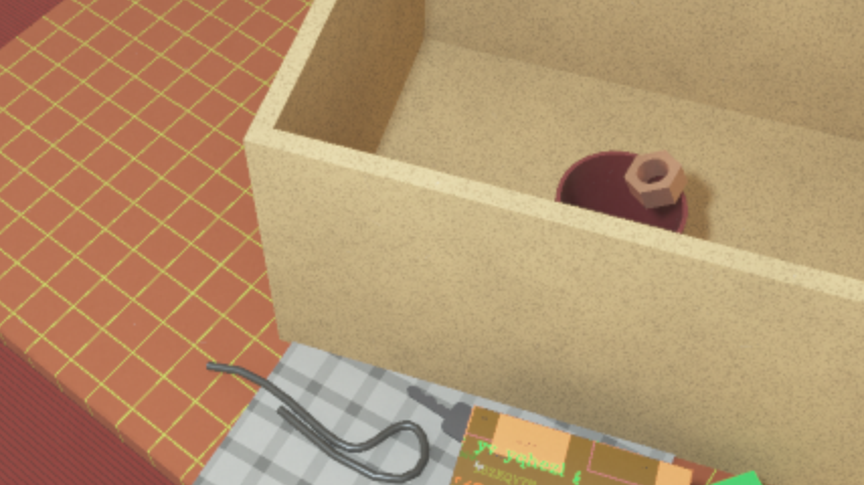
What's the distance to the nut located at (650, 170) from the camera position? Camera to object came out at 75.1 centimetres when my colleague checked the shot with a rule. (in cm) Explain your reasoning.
Distance: about 75.1 cm, as given
There's nothing to calculate: the depth is 75.1 cm.
